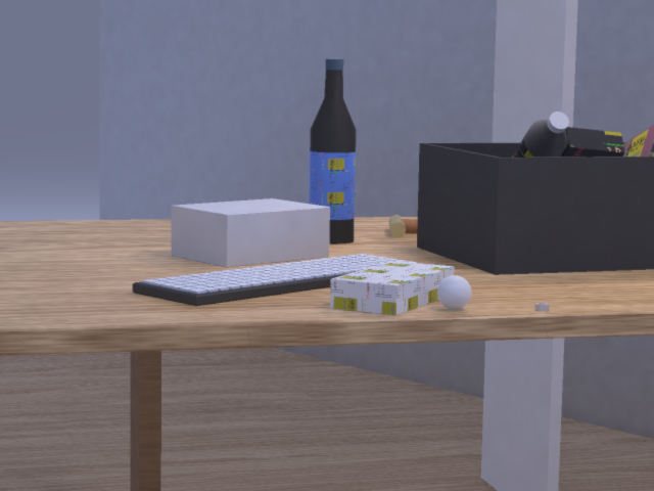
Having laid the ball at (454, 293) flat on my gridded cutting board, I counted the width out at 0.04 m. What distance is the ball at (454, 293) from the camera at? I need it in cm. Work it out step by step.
Real size ≈ 4.0 cm (given)
Opposite edges: (437, 292), (470, 292)
Size in the image = 470 − 437 = 33 px
Focal length ≈ 1550 px
Distance = focal length × real size ÷ size in the image = 1550 × 4.0 ÷ 33 = 187.9 cm
